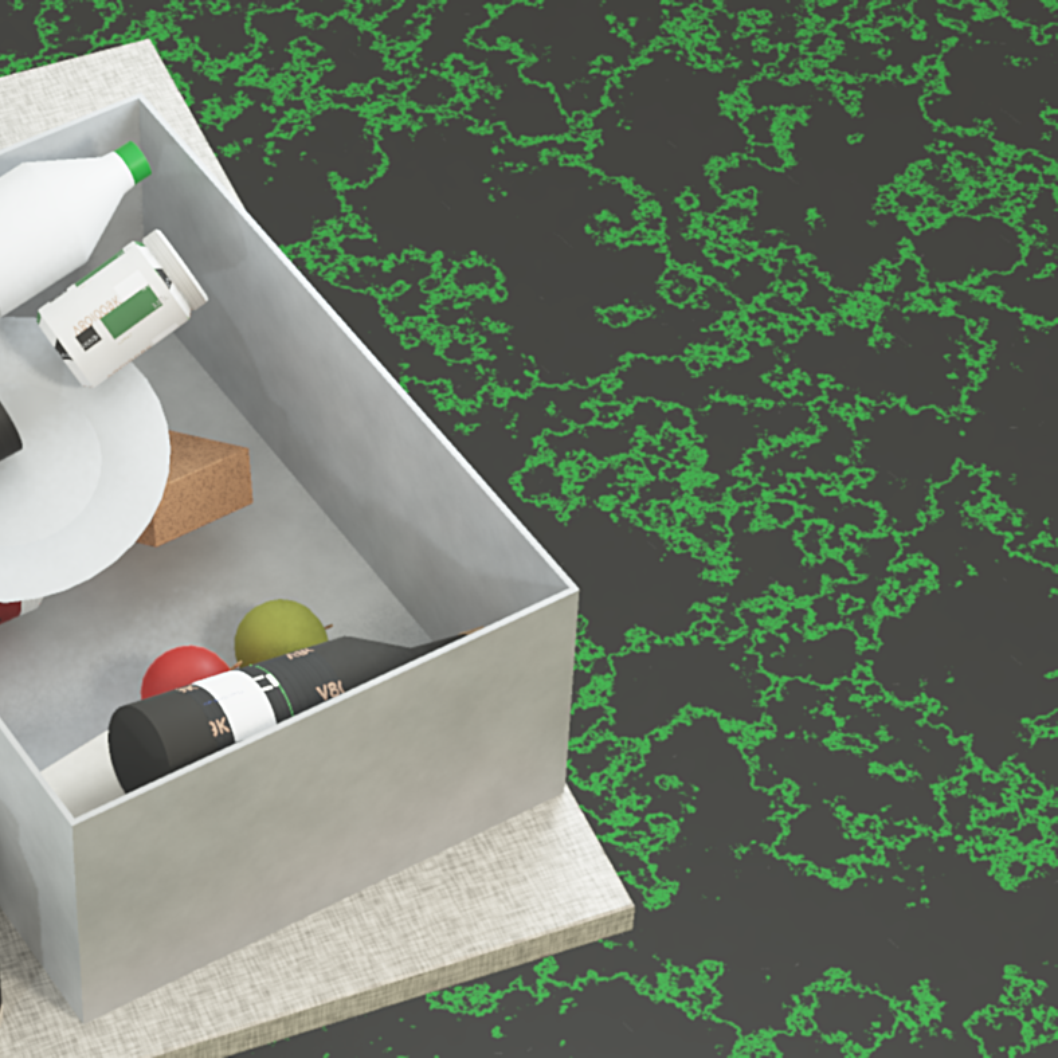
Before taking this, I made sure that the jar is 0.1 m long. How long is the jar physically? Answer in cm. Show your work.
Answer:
Actual size ≈ 10.0 cm (given)
So the length is 10.0 cm.
